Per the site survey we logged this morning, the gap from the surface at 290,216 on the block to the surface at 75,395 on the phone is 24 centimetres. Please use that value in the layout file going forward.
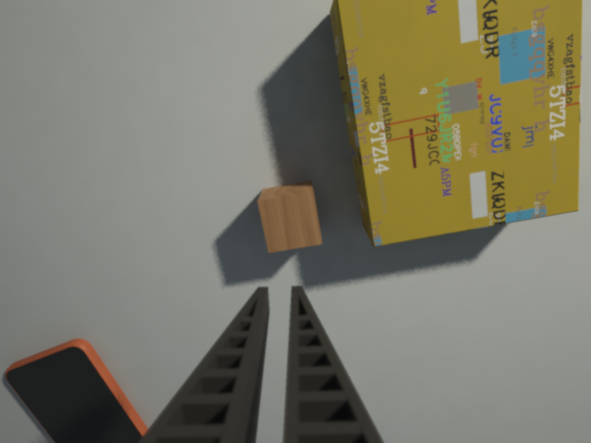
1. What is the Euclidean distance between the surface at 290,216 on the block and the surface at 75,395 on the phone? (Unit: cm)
The stated value is 24 centimetres.
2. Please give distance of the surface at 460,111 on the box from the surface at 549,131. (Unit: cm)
Straight line: 5.1 centimetres.
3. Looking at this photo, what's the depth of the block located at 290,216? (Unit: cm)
23.6 centimetres from the camera.
